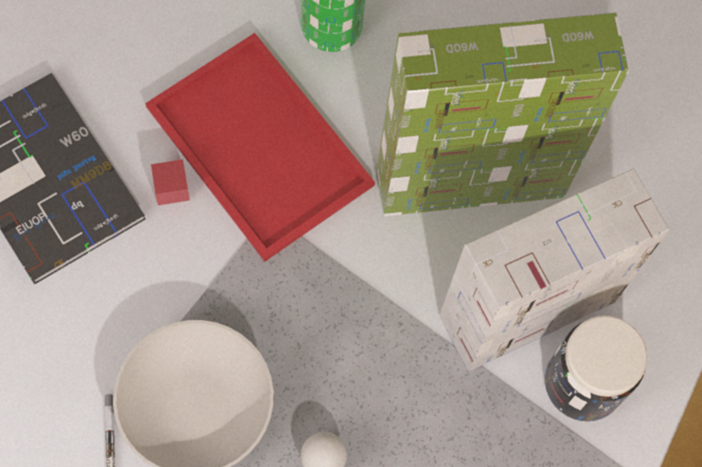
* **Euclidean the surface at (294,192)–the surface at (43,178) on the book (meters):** 0.25
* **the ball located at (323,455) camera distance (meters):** 1.34
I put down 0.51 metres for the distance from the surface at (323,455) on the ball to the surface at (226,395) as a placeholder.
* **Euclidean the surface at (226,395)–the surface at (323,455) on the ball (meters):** 0.12
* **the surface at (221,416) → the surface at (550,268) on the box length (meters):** 0.36
